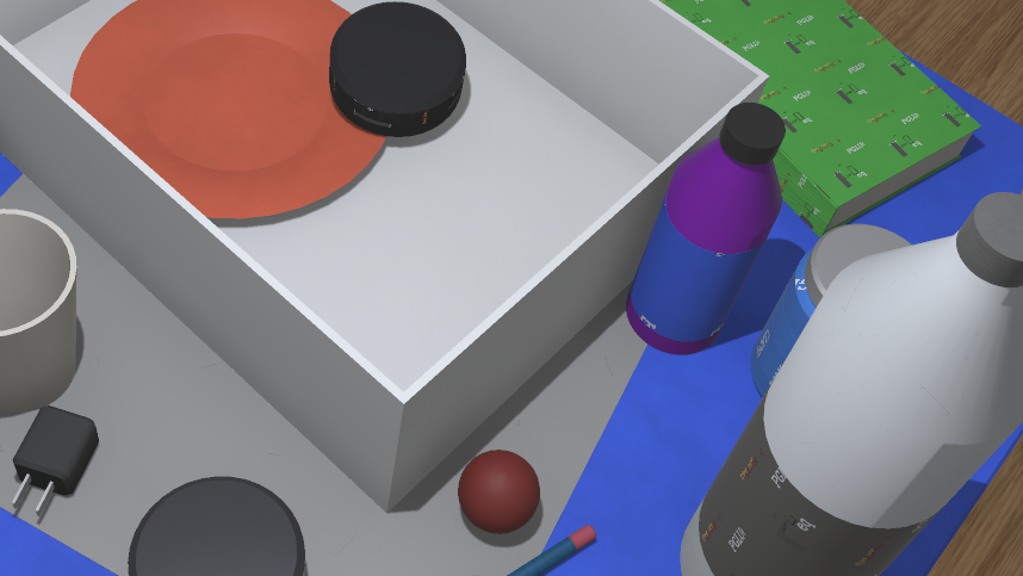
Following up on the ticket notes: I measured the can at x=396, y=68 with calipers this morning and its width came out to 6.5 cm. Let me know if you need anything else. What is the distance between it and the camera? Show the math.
Physical span ≈ 6.5 cm (given)
Edge pixels: (329, 69), (465, 69)
Span in pixels = 465 - 329 = 136 px
Focal length ≈ 1350 px
Distance = focal length × physical span / span in pixels = 1350 × 6.5 / 136 = 64.5 cm
